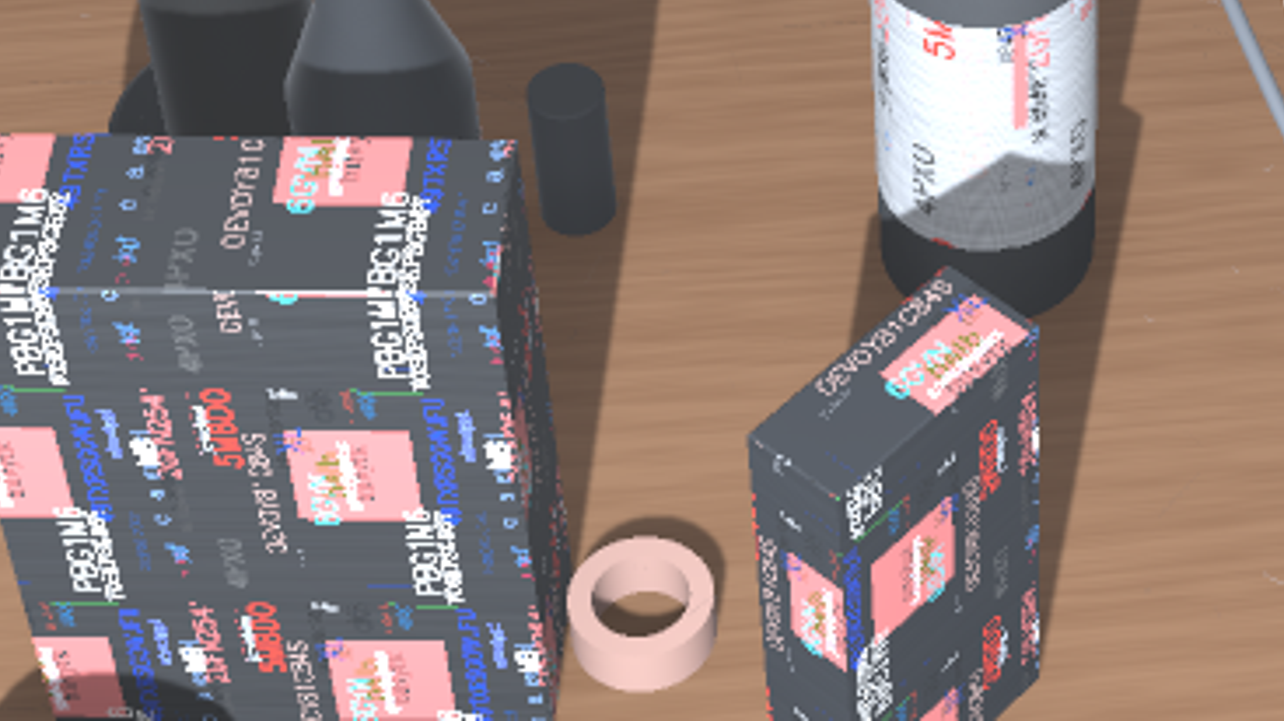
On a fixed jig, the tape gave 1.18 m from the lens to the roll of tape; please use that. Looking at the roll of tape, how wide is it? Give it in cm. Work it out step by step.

Distance from the camera = 118.0 cm (given)
Endpoints: (573, 623), (712, 605)
Span in pixels = √((712 − 573)² + (623 − 605)²) = 140 px
Focal length ≈ 4260 px
Real span = distance from the camera × span in pixels / focal length = 118.0 × 140 / 4260 = 3.9 cm
